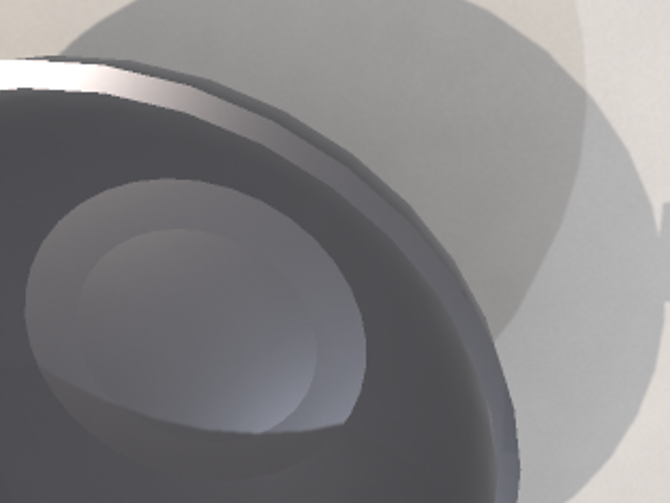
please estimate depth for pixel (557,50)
133 millimeters
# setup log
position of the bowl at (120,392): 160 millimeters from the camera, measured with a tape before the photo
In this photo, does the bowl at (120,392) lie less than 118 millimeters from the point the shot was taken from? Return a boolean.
false
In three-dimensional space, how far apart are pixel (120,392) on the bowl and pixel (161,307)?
19 millimeters
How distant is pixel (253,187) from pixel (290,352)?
29 millimeters
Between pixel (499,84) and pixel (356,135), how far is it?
23 millimeters
